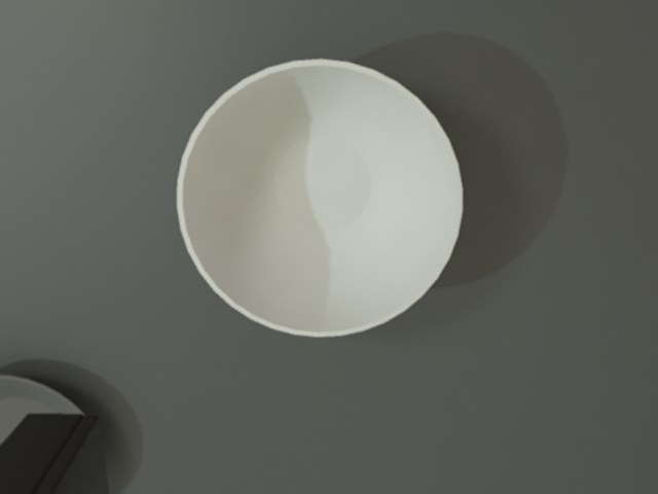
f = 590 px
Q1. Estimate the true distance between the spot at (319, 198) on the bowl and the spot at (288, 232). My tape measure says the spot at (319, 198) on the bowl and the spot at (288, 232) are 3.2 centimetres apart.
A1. 3.2 centimetres.

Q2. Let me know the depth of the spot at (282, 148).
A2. 38.8 centimetres.

